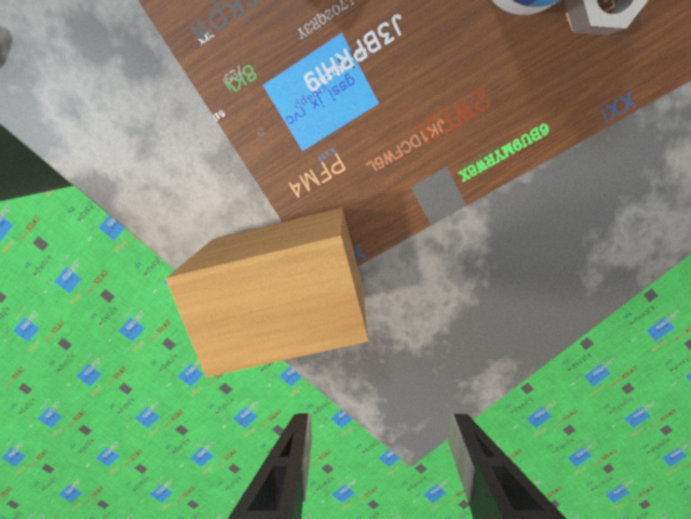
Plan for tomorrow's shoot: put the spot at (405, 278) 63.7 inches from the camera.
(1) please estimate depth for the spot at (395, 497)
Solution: 47.1 inches.
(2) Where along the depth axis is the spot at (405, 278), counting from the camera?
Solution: 10.7 inches.
